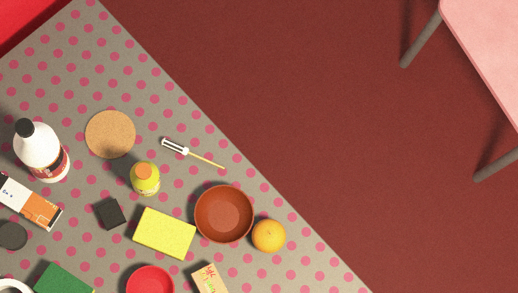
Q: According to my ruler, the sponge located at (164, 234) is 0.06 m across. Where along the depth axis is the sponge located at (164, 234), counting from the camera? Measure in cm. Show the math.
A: Real span ~ 6.0 cm, as given
Edges: (157, 250), (171, 217)
Apparent span = sqrt((171 - 157)**2 + (250 - 217)**2) = 36 px
Focal length ~ 940 px
Depth = focal length * real span / apparent span = 940 * 6.0 / 36 = 156.7 cm
